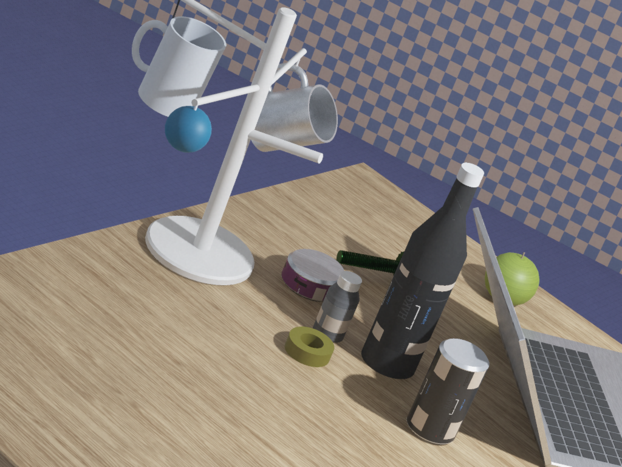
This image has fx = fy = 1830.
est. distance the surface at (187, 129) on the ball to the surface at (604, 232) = 10 ft
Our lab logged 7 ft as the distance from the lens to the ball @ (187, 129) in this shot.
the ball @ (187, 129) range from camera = 7 ft
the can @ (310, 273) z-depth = 8 ft
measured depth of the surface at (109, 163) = 15 ft
